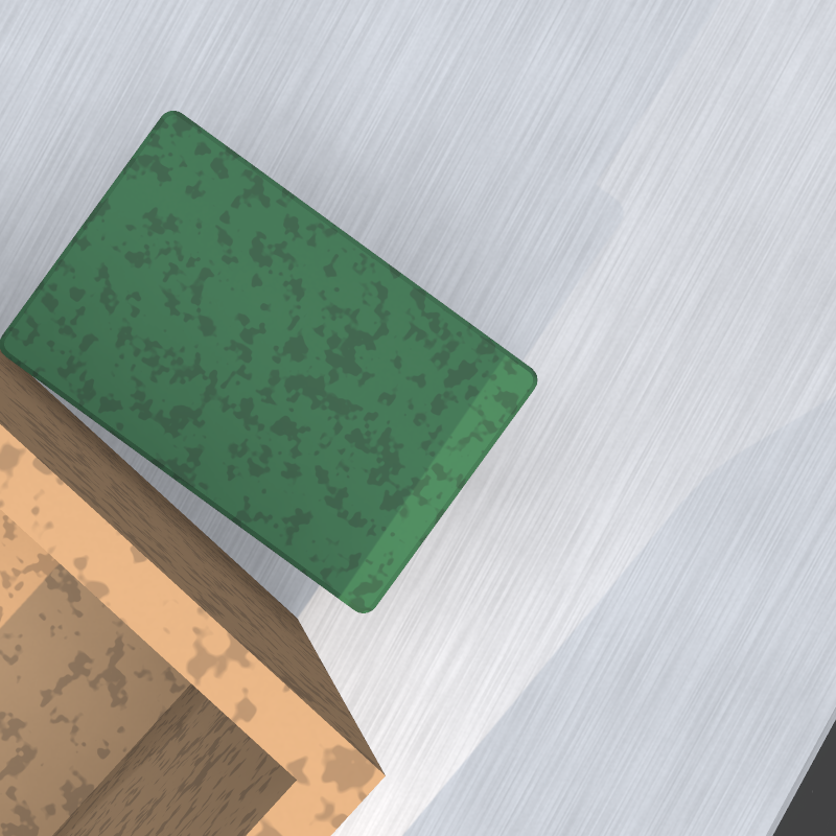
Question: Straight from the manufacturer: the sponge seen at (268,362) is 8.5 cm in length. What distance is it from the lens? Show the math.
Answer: True span = 8.5 cm (your figure)
Endpoints: (81, 226), (454, 498)
Span in the image = sqrt((454 - 81)^2 + (498 - 226)^2) = 462 px
Focal length ≈ 1950 px
Depth = focal length * true span / span in the image = 1950 * 8.5 / 462 = 35.9 cm
